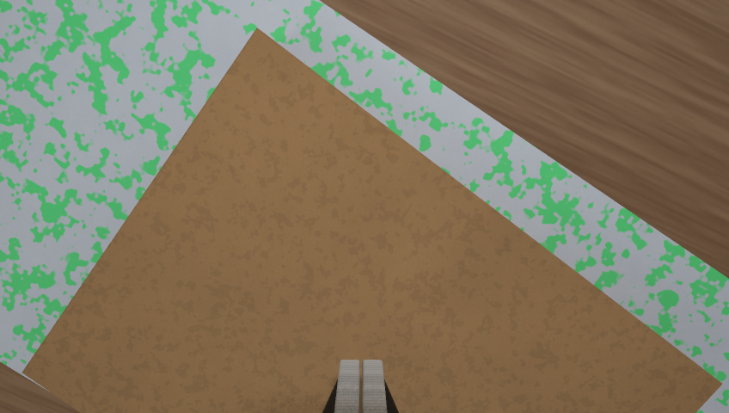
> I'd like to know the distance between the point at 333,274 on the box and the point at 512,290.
A string stretched from the point at 333,274 on the box to the point at 512,290 would measure 7.2 cm.
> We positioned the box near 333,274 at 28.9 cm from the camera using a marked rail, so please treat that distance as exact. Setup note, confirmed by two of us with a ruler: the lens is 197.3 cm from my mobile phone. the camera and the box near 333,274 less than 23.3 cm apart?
nope
